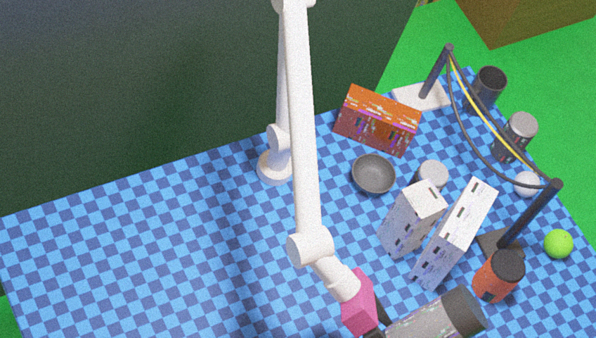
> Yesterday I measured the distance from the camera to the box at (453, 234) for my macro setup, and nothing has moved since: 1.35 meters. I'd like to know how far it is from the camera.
1.35 meters
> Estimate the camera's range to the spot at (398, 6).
1.81 meters
